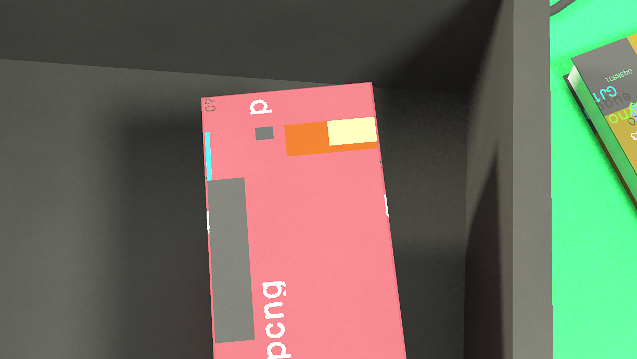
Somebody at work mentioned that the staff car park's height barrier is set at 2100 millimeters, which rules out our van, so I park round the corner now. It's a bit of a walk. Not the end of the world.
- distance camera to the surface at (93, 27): 579 millimeters.
